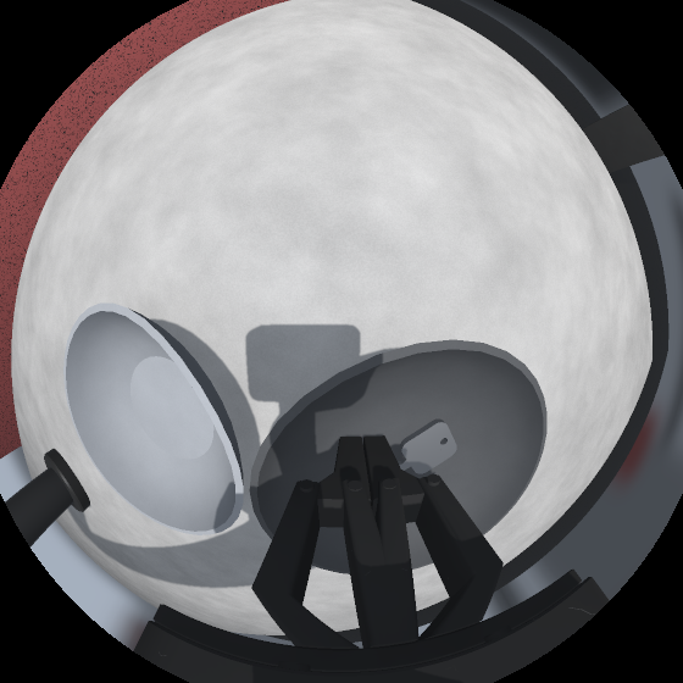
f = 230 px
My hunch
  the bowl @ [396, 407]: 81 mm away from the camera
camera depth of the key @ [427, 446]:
98 mm
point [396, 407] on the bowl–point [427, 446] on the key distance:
27 mm
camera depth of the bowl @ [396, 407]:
98 mm
